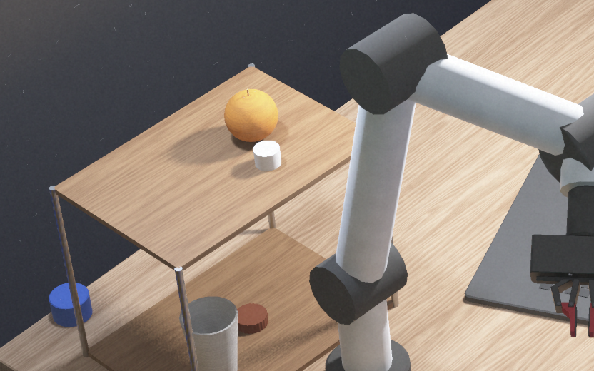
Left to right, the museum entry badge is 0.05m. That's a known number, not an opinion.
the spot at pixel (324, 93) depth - 4.36m.
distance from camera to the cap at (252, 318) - 3.47m.
